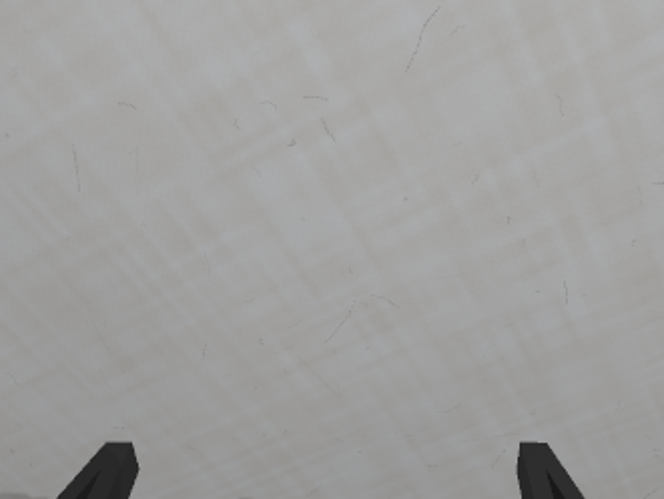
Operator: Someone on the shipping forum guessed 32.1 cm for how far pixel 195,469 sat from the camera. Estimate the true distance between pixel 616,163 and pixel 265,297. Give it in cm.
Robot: 10.6 cm
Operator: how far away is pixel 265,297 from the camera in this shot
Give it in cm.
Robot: 21.2 cm
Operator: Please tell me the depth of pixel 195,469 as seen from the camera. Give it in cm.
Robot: 24.8 cm
